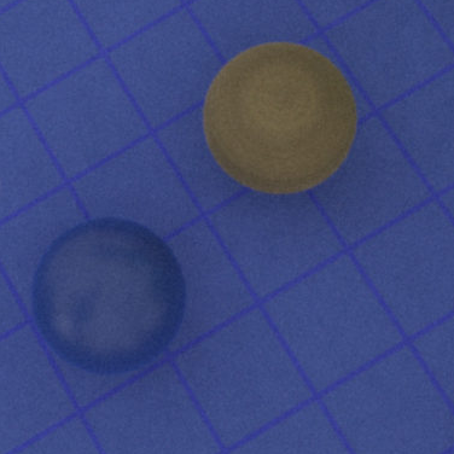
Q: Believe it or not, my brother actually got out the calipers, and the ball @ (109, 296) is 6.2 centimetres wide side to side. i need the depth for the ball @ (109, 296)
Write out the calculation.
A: True size = 6.2 cm (given)
Opposite edges: (31, 296), (186, 296)
Size in pixels = 186 - 31 = 155 px
Focal length ≈ 1080 px
Distance from the camera = focal length × true size / size in pixels = 1080 × 6.2 / 155 = 43.2 cm
